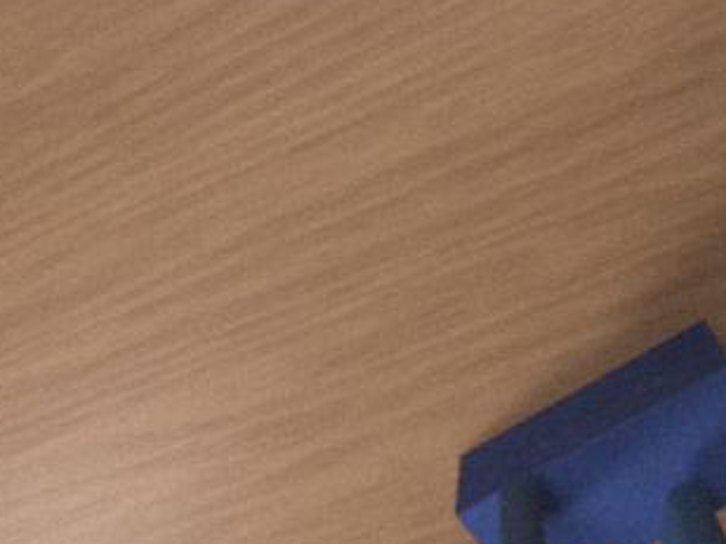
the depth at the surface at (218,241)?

Roughly 184 mm from the viewpoint.

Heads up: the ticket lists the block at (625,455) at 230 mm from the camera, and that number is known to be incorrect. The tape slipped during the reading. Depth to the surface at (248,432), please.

I'd estimate 199 mm.

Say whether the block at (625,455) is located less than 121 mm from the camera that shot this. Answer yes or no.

no

